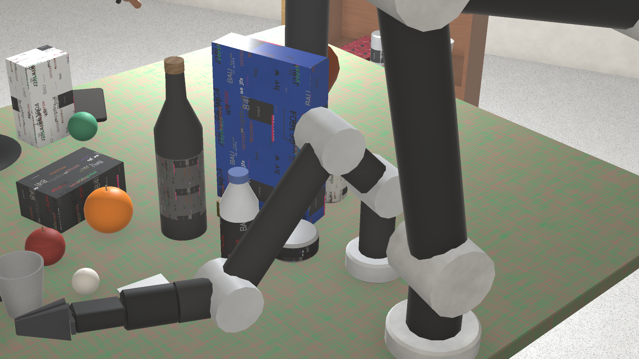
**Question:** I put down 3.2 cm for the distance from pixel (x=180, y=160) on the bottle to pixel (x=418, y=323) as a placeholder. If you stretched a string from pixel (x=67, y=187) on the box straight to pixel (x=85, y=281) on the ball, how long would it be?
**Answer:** From pixel (x=67, y=187) on the box to pixel (x=85, y=281) on the ball it is 22.3 cm.

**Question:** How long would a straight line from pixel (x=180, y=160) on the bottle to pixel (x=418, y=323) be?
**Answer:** The 3D distance between pixel (x=180, y=160) on the bottle and pixel (x=418, y=323) comes to 45.8 cm.

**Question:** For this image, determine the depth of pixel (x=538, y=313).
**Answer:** The camera depth at pixel (x=538, y=313) is 138.7 cm.

